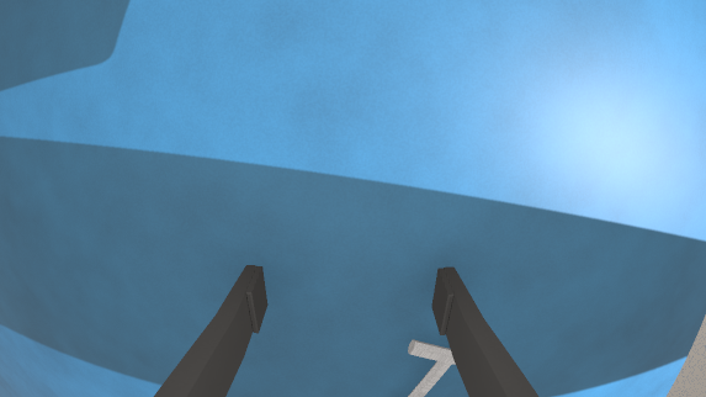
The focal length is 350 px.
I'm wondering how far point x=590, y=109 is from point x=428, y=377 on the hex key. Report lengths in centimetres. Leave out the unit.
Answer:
12.7
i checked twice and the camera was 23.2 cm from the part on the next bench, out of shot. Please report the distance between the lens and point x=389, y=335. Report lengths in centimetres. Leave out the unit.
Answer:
13.5
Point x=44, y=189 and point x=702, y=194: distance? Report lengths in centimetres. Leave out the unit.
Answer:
30.9
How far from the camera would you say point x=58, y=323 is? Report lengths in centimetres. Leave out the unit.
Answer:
15.2
